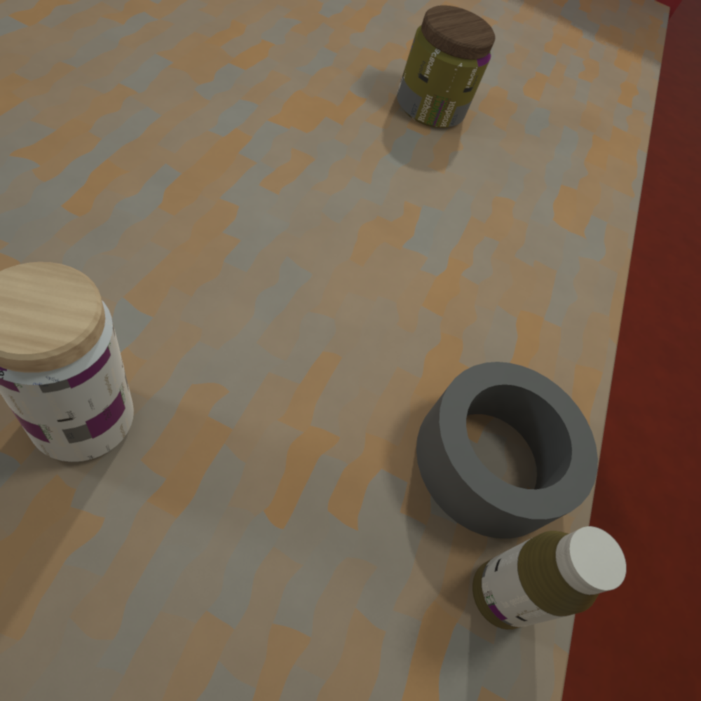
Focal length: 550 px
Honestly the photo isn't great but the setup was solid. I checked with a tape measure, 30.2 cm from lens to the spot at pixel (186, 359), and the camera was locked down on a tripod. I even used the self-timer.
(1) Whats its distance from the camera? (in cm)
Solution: The camera is 30.2 cm from the spot at pixel (186, 359).
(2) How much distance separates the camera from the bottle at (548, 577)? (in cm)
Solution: That's 21.4 cm.
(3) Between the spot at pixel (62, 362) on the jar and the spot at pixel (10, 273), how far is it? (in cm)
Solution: 4 cm
